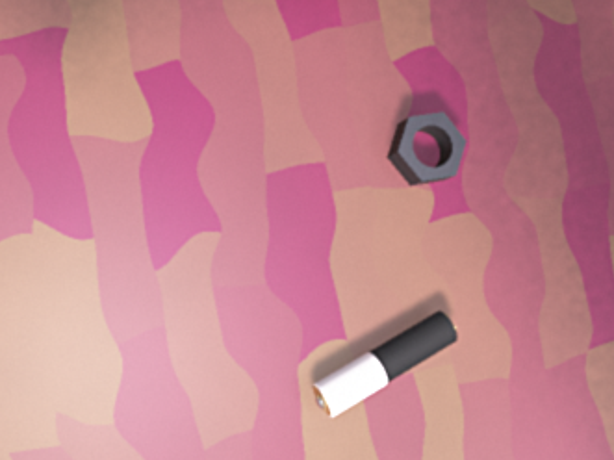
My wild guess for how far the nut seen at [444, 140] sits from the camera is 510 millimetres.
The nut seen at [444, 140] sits 336 millimetres from the camera.
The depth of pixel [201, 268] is 318 millimetres.
